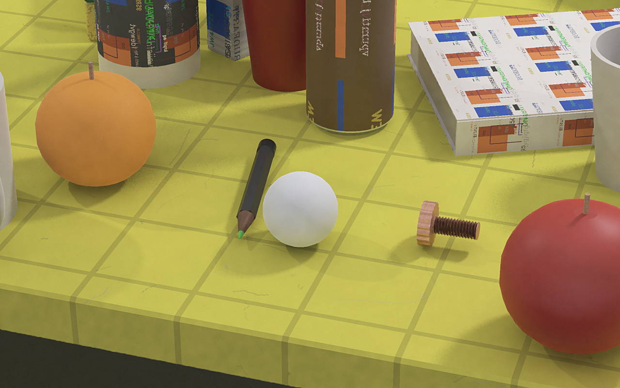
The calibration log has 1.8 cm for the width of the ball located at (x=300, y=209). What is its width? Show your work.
True size ≈ 1.8 cm (given)
No estimate is needed, so the answer is 1.8 cm.
